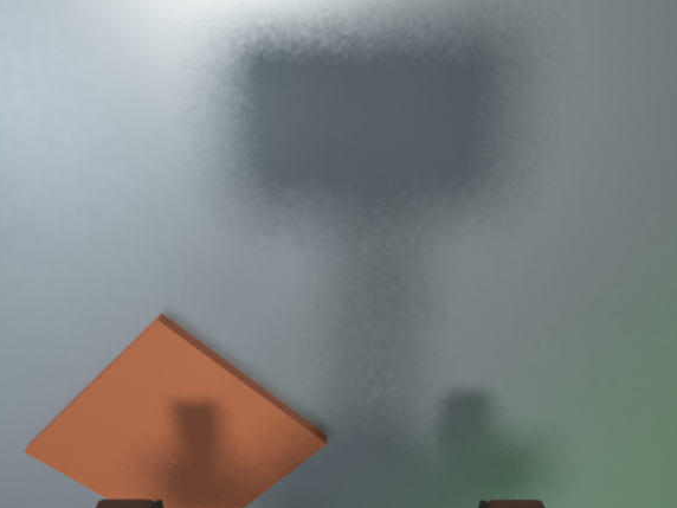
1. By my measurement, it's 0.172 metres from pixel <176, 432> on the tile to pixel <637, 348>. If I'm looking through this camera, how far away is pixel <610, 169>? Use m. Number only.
0.16
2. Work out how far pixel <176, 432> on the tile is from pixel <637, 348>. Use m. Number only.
0.172
